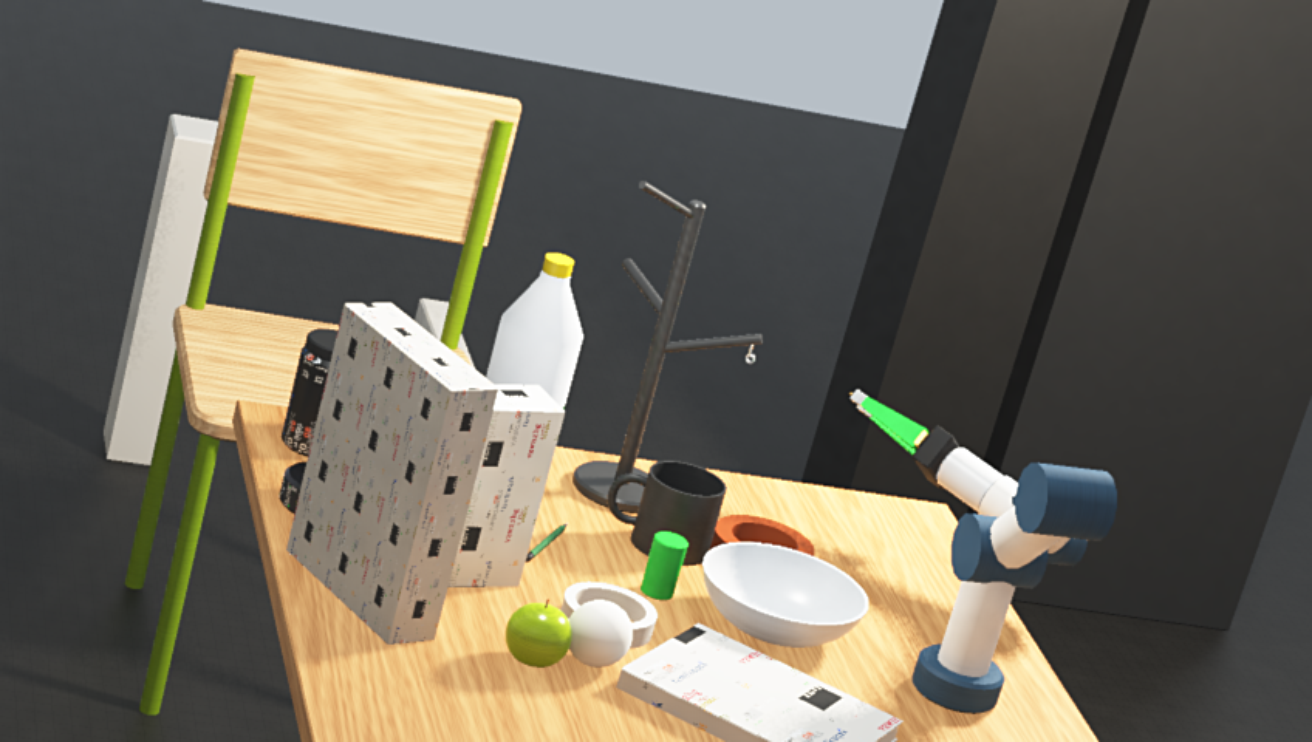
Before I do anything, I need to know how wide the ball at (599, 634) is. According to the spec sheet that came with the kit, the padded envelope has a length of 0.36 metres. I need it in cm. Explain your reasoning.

Distance ≈ 328.1 cm
Endpoints: (573, 633), (632, 633)
Apparent size = 632 - 573 = 59 px
Focal length ≈ 3310 px
True size = distance * apparent size / focal length = 328.1 * 59 / 3310 = 5.8 cm
